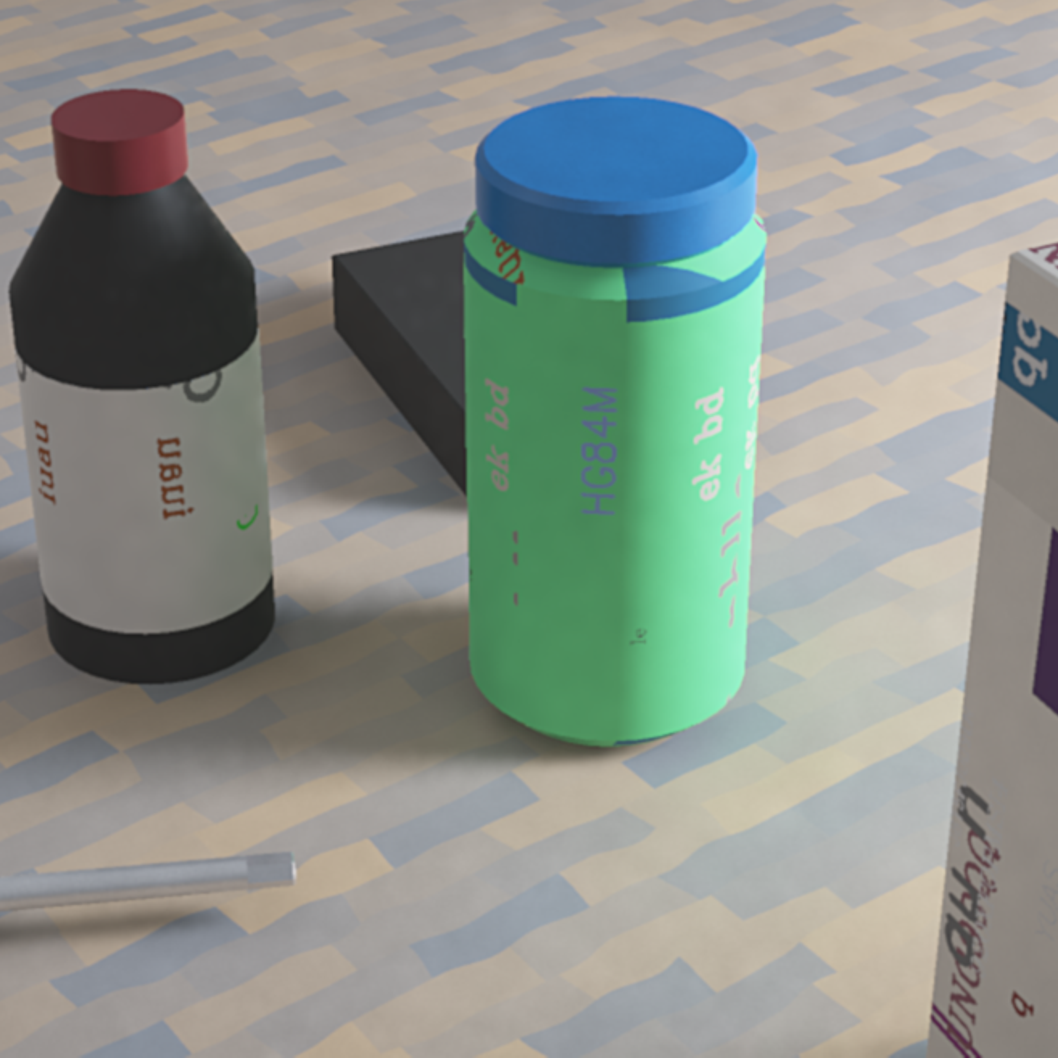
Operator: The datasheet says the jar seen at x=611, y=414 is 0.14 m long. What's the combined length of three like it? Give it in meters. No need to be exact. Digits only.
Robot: 0.42
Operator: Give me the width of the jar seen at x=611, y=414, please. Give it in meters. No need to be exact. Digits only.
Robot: 0.06
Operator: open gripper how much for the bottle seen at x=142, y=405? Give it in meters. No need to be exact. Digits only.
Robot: 0.05
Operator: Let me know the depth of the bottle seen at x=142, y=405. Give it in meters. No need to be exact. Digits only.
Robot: 0.56
